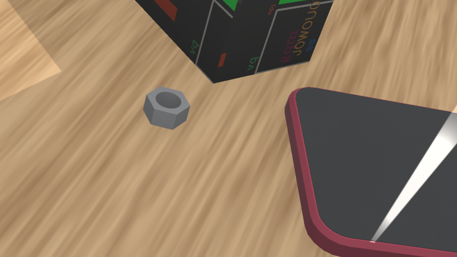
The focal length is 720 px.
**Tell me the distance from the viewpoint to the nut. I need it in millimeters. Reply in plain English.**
The nut is at a depth of 231 mm.

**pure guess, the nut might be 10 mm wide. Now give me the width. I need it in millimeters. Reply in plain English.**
The span of the nut from edge to edge is 14 mm.

